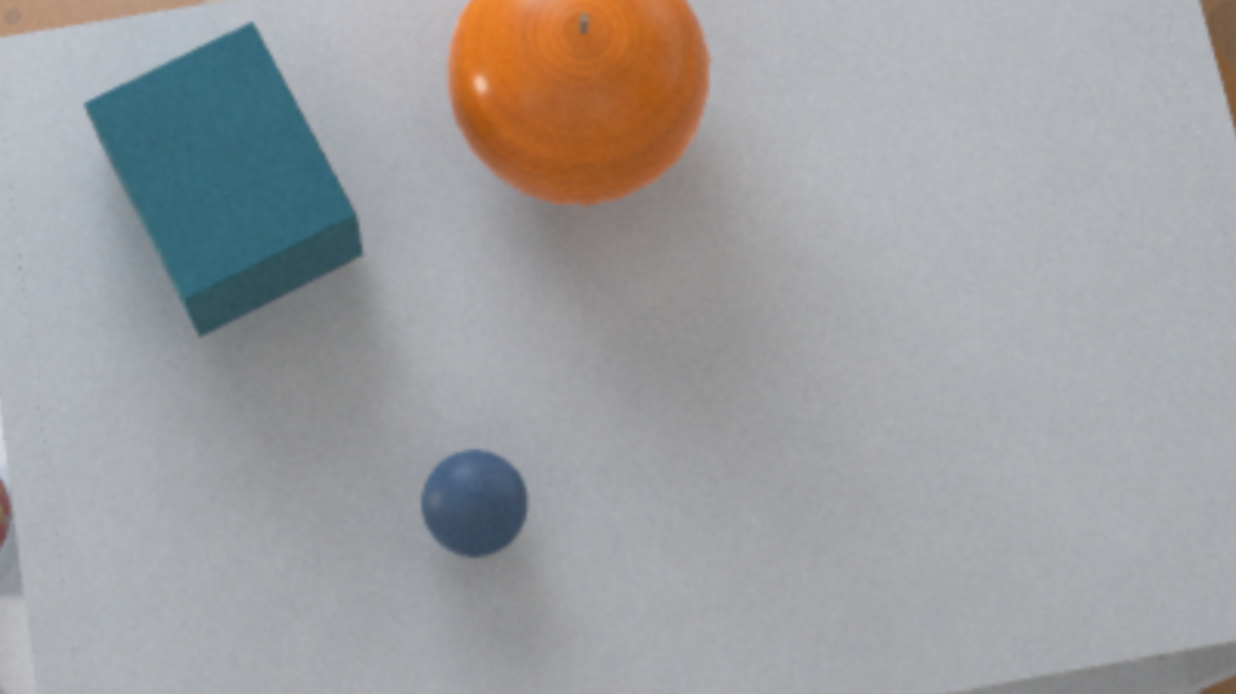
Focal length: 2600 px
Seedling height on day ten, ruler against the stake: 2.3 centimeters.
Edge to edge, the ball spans 3 centimeters.
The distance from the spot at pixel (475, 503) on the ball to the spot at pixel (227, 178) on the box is 11.7 centimeters.
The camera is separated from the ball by 73.1 centimeters.
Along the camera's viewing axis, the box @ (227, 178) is 74.4 centimeters out.
